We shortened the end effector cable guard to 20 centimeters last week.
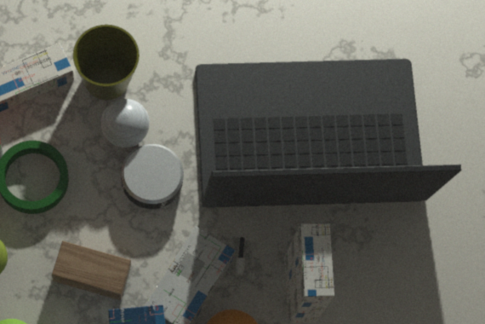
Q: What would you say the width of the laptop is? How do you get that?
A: Depth ≈ 181.7 cm
Endpoints: (198, 135), (418, 129)
Size in the image = sqrt((418 - 198)^2 + (135 - 129)^2) = 220 px
Focal length ≈ 1310 px
True size = depth * size in the image / focal length = 181.7 * 220 / 1310 = 30.5 cm
